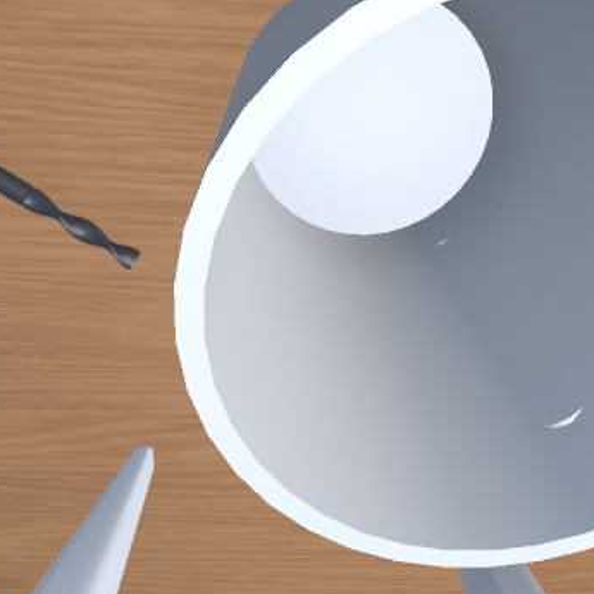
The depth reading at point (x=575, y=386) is 10 cm.
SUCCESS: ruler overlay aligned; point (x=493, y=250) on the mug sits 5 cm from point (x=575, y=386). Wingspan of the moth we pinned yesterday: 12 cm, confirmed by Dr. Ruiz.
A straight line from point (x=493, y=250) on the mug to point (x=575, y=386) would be 5 cm long.
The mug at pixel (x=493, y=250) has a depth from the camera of 14 cm.
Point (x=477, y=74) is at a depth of 16 cm.
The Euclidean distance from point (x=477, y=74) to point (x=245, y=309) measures 11 cm.
